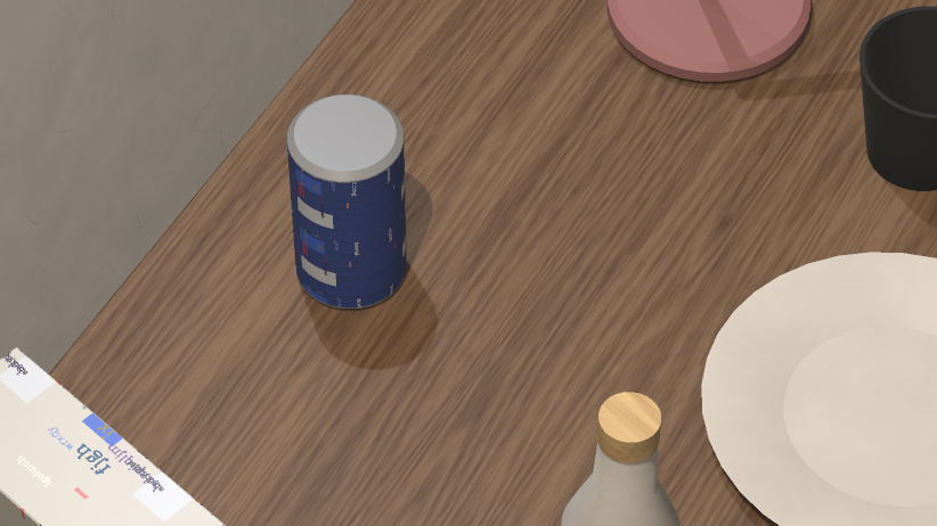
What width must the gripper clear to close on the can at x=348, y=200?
6 cm
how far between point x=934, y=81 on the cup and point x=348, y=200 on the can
40 cm
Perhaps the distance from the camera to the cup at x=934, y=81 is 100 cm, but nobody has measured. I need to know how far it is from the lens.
177 cm
